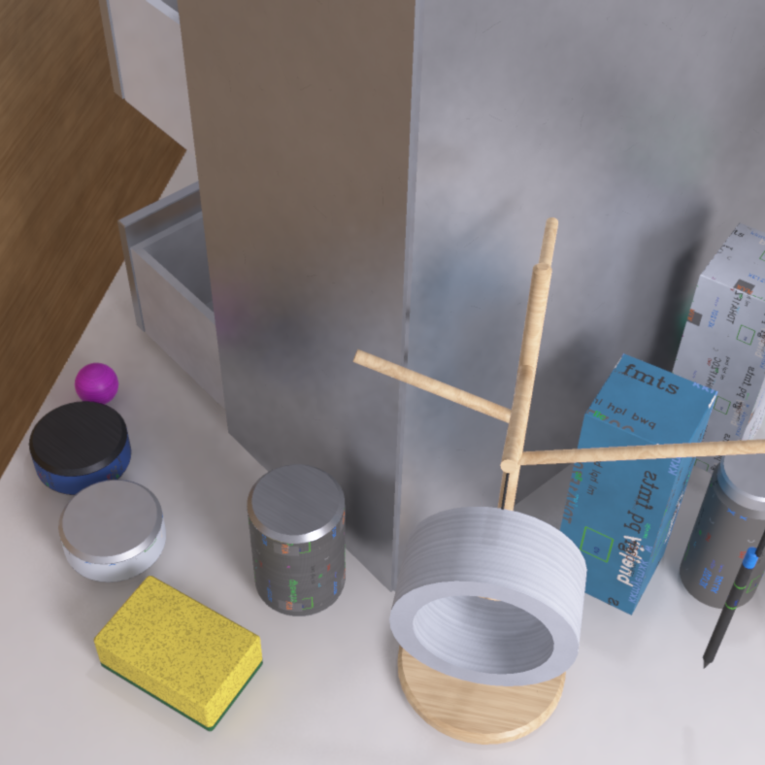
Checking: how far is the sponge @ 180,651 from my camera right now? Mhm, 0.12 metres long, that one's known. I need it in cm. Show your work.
Real size = 12.0 cm (from the question)
Opposite edges: (116, 612), (243, 689)
Size in the image = sqrt((243 - 116)^2 + (689 - 612)^2) = 149 px
Focal length ≈ 1220 px
Distance from the camera = focal length * real size / size in the image = 1220 * 12.0 / 149 = 98.3 cm
